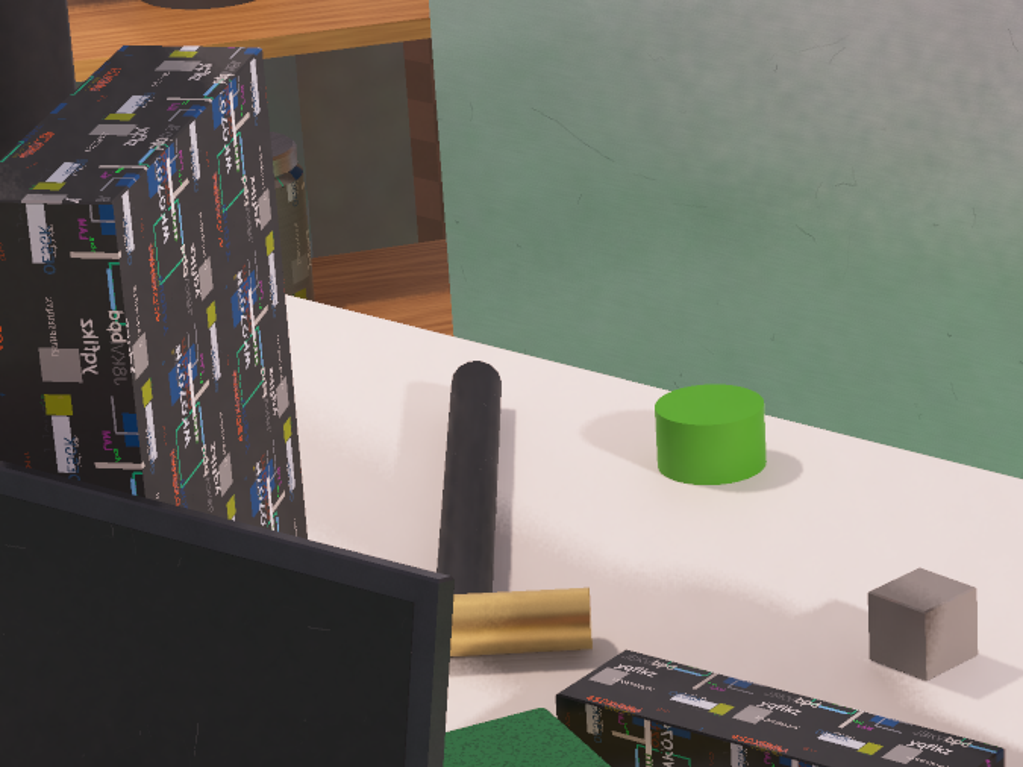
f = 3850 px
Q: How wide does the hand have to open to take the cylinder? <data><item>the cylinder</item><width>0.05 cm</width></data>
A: 0.05 cm can't be right. It looks like about 0.05 metres.
